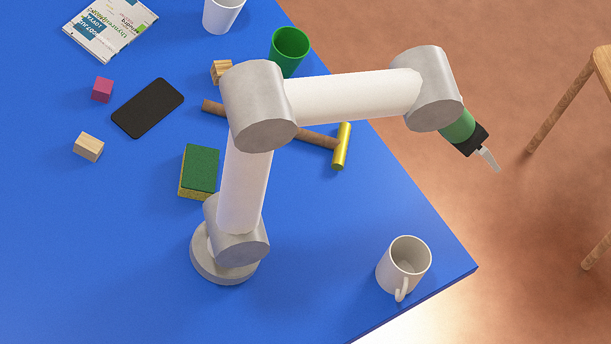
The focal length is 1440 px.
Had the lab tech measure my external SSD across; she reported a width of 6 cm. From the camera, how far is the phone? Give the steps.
Real size ≈ 7.5 cm
Endpoints: (136, 94), (158, 121)
Size in pixels = √((158 − 136)² + (121 − 94)²) = 35 px
Distance from the camera = focal length × real size / size in pixels = 1440 × 7.5 / 35 = 308.6 cm
